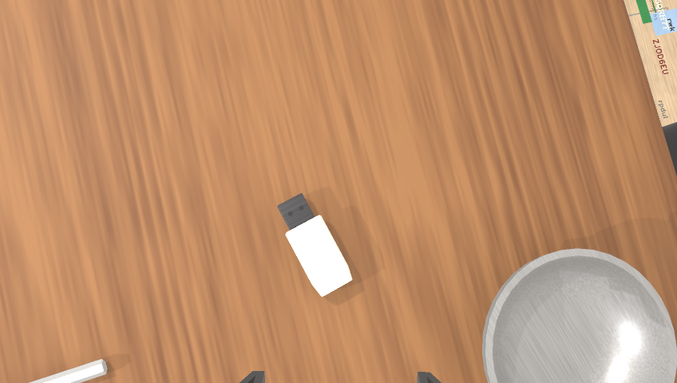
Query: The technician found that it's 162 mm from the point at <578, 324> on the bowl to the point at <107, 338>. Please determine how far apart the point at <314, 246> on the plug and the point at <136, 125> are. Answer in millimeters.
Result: The 3D distance between the point at <314, 246> on the plug and the point at <136, 125> comes to 74 mm.
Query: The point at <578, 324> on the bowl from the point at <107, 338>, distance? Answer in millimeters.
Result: Measured in 3D, the distance from the point at <578, 324> on the bowl to the point at <107, 338> is 162 mm.
